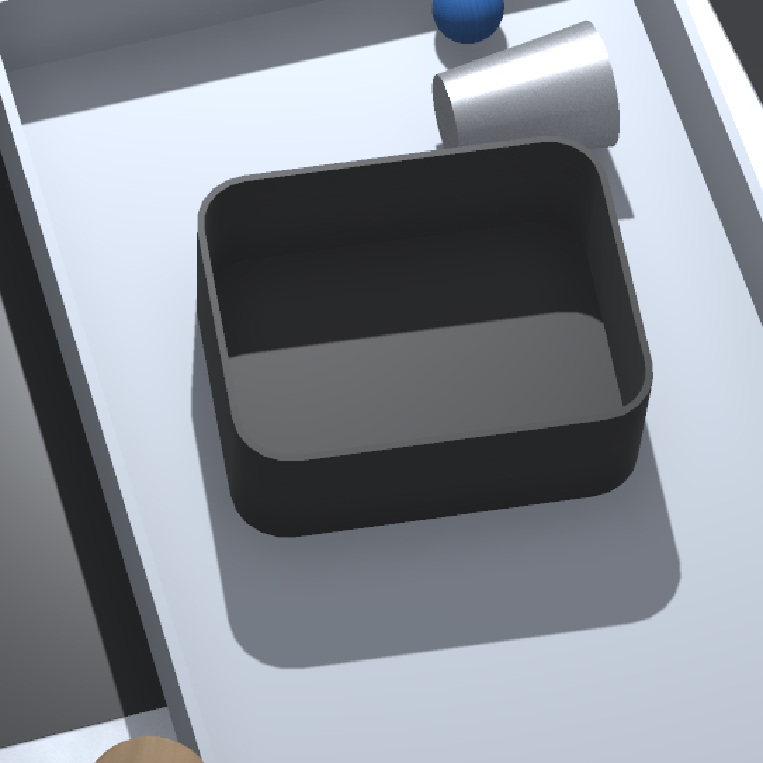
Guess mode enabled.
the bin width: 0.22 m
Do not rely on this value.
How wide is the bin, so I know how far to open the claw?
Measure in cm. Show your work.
Depth ≈ 236.3 cm
Edges: (206, 364), (638, 306)
Apparent size = sqrt((638 - 206)^2 + (364 - 306)^2) = 436 px
Focal length ≈ 4240 px
Physical size = depth * apparent size / focal length = 236.3 * 436 / 4240 = 24.3 cm
